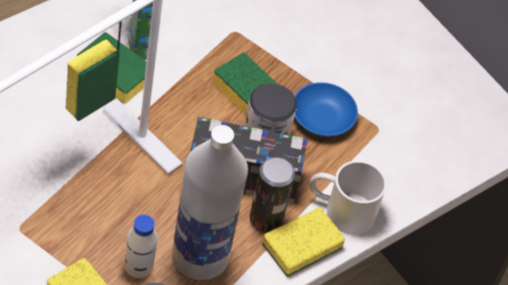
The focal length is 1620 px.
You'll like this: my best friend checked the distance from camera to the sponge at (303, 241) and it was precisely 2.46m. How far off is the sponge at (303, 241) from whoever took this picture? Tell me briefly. 2.46m.
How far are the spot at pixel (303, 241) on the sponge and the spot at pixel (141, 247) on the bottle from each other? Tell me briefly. Straight line: 0.26m.
